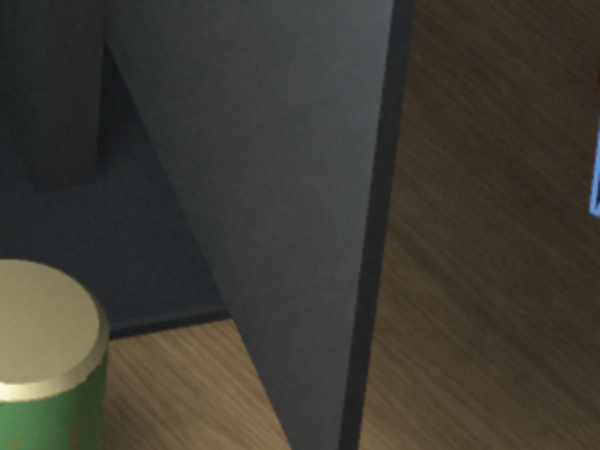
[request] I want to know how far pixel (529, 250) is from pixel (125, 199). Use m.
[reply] 0.17
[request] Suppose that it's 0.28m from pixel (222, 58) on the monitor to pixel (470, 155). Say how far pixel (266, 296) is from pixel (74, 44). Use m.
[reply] 0.2
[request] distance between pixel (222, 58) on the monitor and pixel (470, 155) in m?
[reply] 0.28
